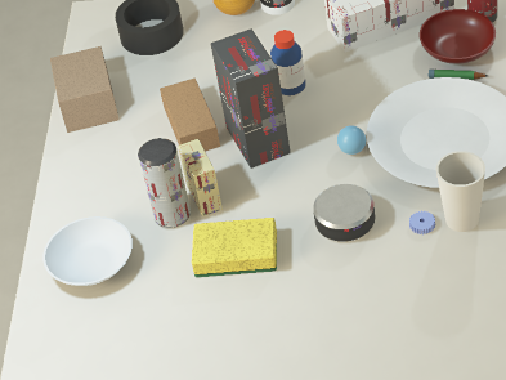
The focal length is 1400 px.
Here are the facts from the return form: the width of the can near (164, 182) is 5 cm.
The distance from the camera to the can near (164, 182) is 183 cm.
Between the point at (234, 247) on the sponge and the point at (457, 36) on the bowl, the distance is 53 cm.
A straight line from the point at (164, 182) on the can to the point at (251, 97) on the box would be 16 cm long.
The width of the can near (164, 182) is 5 cm.
